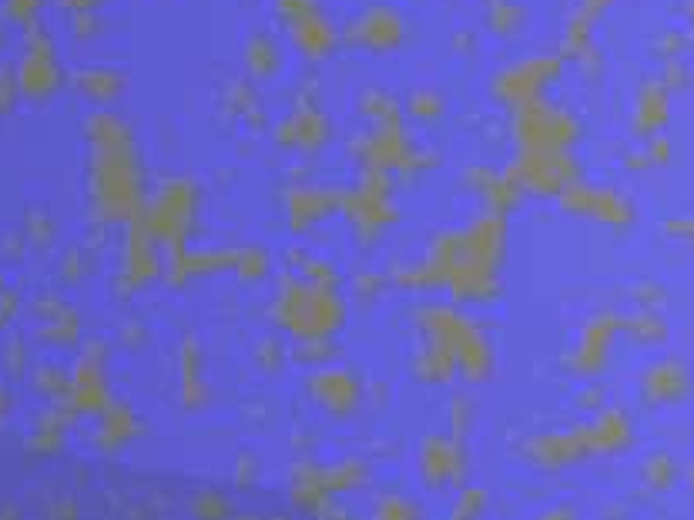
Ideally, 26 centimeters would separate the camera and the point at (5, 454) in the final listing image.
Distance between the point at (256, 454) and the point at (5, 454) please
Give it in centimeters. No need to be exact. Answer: 6
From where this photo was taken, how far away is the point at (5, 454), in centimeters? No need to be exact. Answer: 23
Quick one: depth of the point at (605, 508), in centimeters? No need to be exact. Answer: 20
